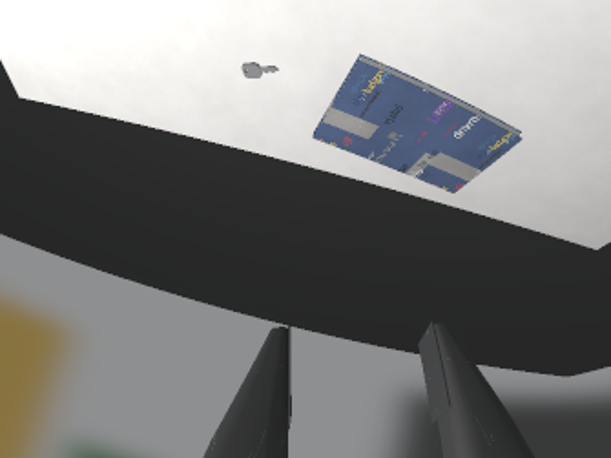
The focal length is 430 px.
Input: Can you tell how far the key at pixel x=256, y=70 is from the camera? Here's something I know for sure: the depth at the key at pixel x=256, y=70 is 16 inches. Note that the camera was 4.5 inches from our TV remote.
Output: 16 inches
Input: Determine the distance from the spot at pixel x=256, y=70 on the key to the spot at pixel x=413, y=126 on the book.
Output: 6.7 inches
